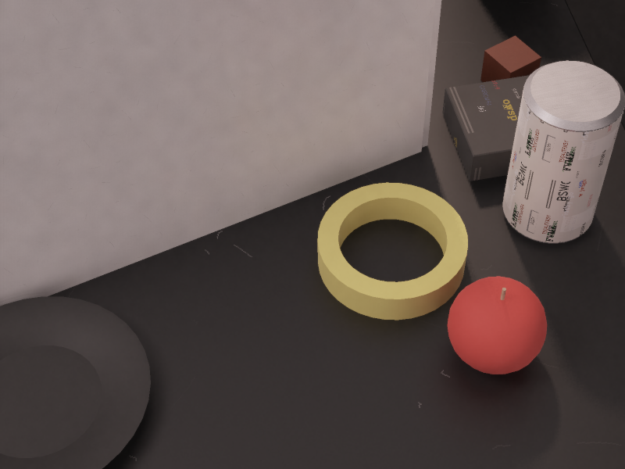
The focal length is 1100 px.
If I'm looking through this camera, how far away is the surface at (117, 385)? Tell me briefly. Roughly 70.8 cm.
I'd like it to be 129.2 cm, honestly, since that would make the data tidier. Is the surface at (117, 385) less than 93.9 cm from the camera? Yes
